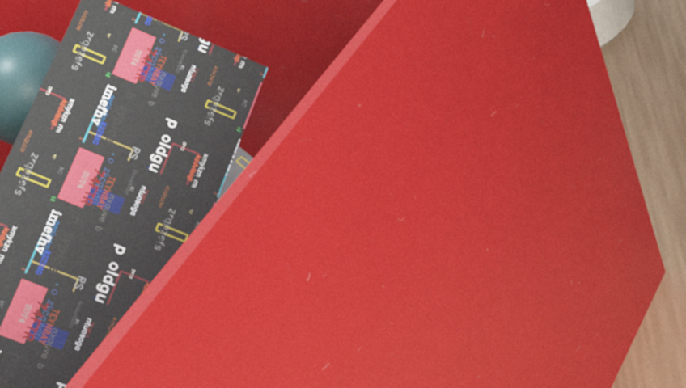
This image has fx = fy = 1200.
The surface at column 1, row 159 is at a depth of 28.8 inches.
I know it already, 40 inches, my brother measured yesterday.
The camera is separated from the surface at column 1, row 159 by 40 inches.
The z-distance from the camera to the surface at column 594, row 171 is 26.5 inches.
